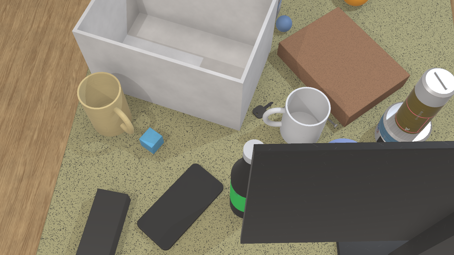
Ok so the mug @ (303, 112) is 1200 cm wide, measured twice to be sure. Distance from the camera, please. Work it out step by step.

1200 cm can't be right, so I'll go by the picture.
Actual size ≈ 11.0 cm
Edge pixels: (282, 136), (321, 92)
Size in the image = √((321 - 282)² + (136 - 92)²) = 59 px
Focal length ≈ 470 px
Depth = focal length × actual size / size in the image = 470 × 11.0 / 59 = 87.6 cm
